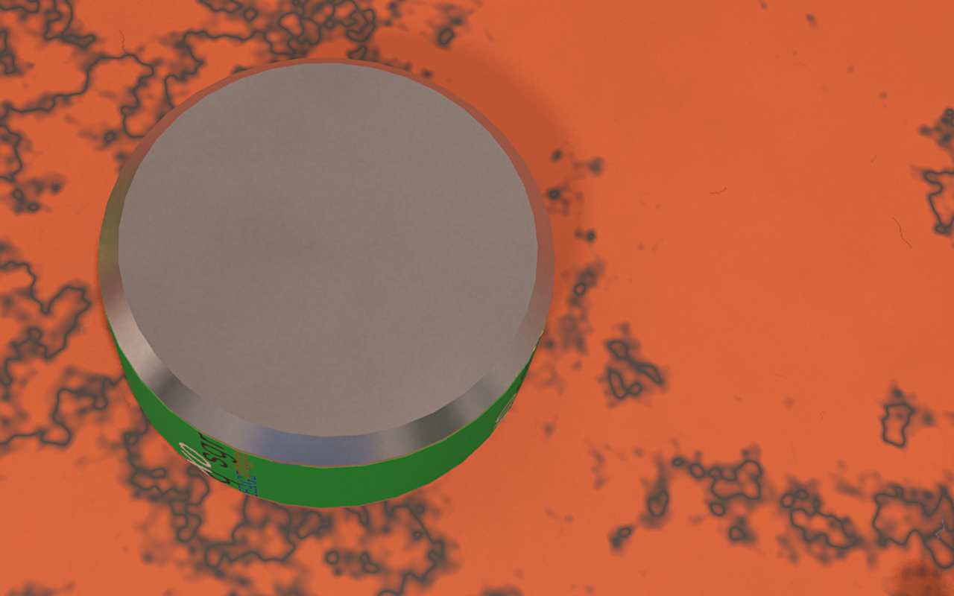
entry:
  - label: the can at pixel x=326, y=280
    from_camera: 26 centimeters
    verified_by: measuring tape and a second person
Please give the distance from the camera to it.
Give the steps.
Distance = 26.0 cm (given)
There's nothing to calculate: the depth is 26.0 cm.
